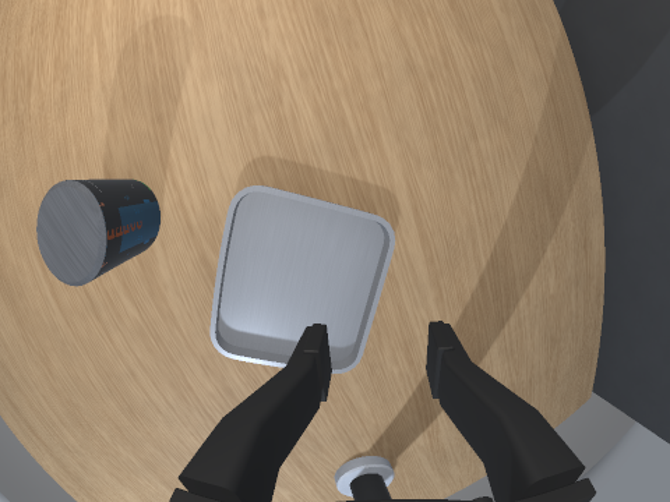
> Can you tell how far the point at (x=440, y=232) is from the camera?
316 millimeters
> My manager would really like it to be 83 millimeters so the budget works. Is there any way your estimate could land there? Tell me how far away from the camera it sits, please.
316 millimeters
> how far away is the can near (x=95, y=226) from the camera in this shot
159 millimeters
